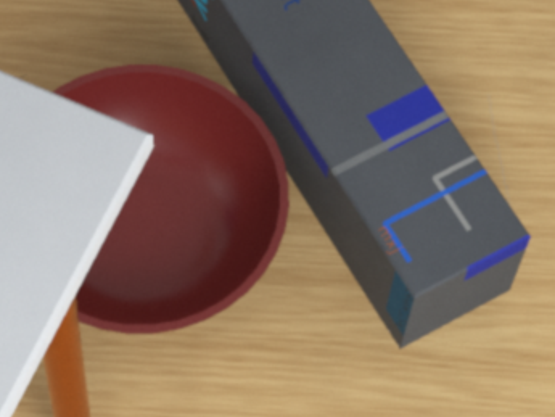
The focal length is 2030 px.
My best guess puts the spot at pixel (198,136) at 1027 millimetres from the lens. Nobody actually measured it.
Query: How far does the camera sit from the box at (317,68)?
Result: 657 millimetres
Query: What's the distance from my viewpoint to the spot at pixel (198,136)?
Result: 683 millimetres
